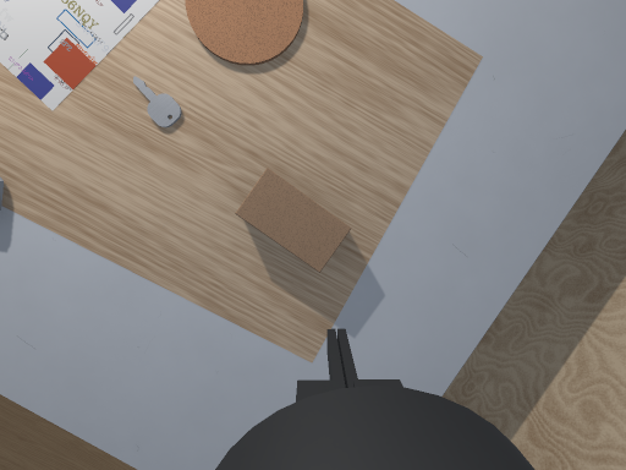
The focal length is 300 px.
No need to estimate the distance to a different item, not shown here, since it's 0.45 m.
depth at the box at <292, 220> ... 0.246 m
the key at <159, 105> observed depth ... 0.256 m
